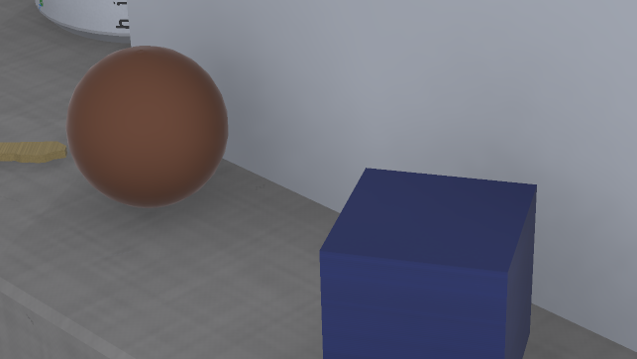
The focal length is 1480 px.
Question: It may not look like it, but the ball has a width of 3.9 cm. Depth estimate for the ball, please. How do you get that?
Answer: Physical size ≈ 3.9 cm (as stated)
Opposite edges: (65, 126), (227, 126)
Size in the image = 227 - 65 = 162 px
Distance from the camera = focal length * physical size / size in the image = 1480 * 3.9 / 162 = 35.6 cm
